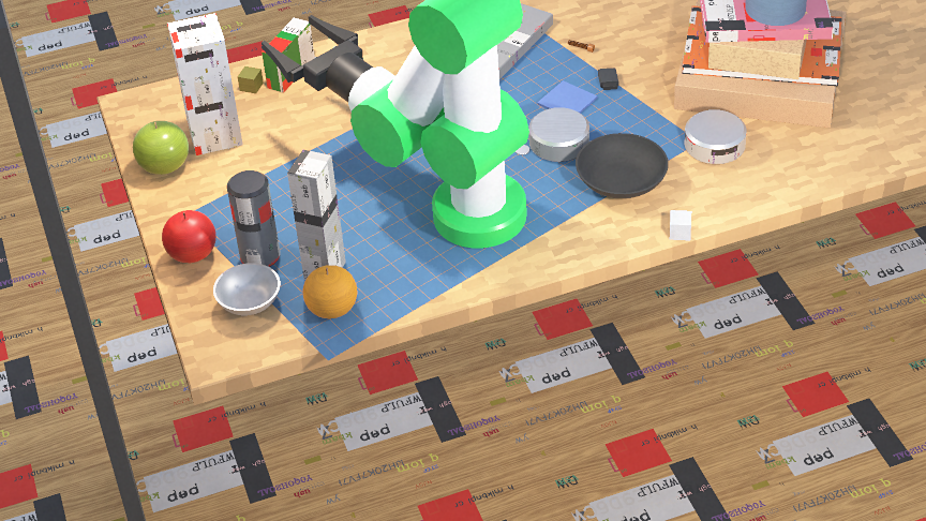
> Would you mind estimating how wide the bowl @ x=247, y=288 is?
8 cm
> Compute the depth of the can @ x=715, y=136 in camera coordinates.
236 cm
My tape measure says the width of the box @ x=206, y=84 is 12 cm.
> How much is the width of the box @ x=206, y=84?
12 cm
